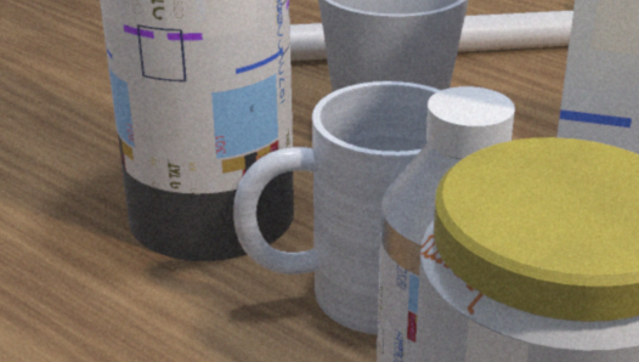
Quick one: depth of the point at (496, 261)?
I'd estimate 10.3 inches.

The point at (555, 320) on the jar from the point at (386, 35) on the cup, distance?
Approximately 12 inches.

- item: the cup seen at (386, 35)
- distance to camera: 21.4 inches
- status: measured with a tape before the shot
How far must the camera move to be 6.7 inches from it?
Going by the figure you gave, it's 14.7 inches.

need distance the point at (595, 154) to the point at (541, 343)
Straight line: 2.8 inches.

